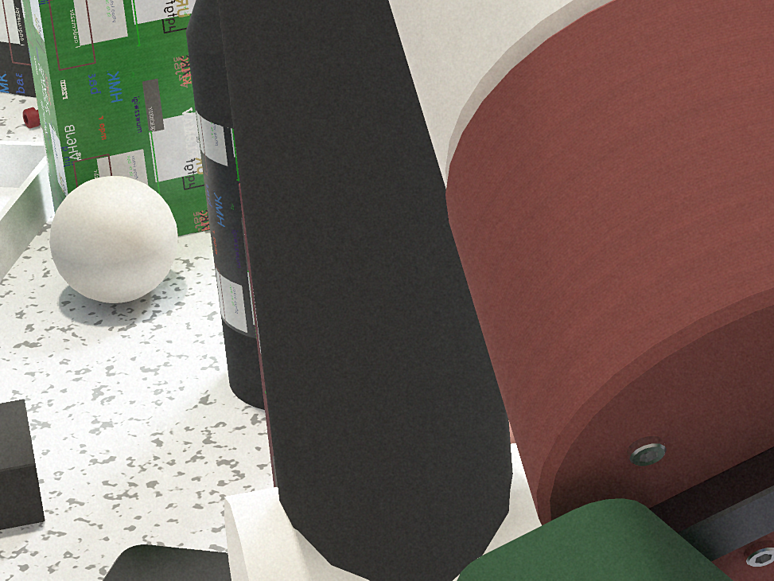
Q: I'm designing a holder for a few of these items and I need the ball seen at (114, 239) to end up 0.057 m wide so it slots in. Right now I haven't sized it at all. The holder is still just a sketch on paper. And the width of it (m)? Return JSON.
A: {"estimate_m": 0.066}
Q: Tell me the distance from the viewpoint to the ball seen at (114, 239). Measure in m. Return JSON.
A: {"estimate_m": 1.173}
